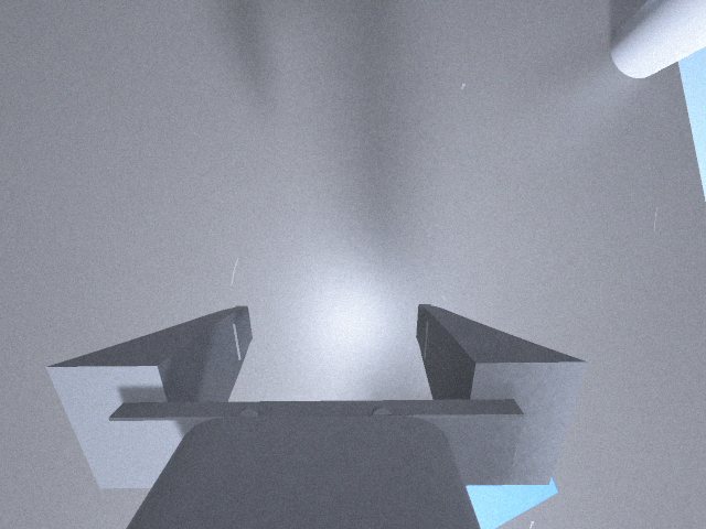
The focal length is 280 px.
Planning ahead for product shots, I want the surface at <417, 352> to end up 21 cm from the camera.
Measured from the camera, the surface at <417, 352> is 24 cm away.
